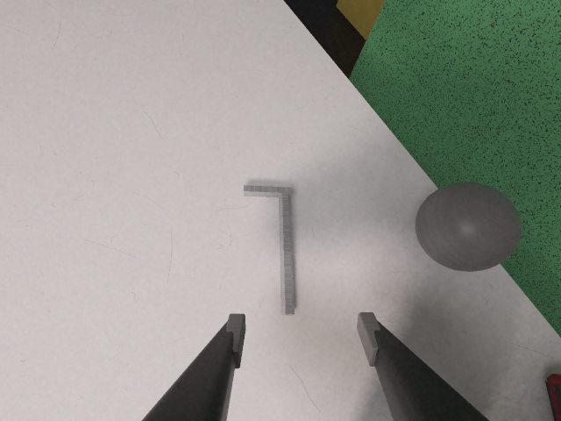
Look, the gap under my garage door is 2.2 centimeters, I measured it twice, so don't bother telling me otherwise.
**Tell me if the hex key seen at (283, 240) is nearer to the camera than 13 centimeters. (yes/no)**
No.

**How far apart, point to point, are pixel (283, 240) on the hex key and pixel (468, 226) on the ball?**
I'd say 10.5 centimeters.

